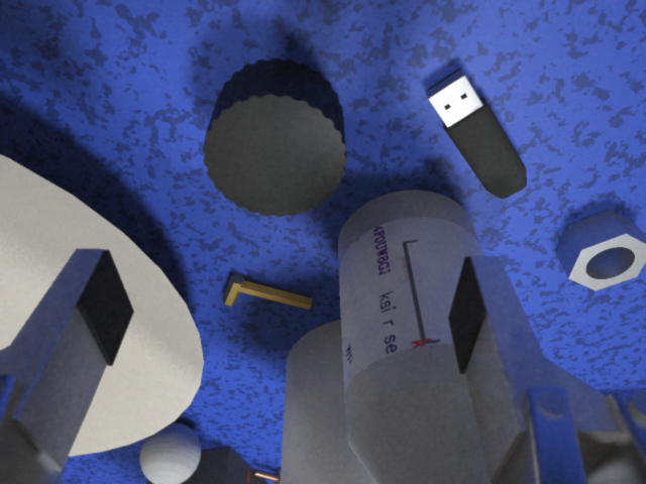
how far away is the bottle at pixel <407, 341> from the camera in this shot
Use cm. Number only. 12.7
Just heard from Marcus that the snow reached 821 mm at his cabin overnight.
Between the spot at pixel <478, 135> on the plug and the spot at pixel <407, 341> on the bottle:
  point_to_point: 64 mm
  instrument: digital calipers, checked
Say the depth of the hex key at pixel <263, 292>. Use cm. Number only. 19.1
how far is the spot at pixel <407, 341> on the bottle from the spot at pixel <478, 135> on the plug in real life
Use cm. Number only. 6.4
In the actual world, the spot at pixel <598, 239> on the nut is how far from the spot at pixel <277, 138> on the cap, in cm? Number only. 11.5
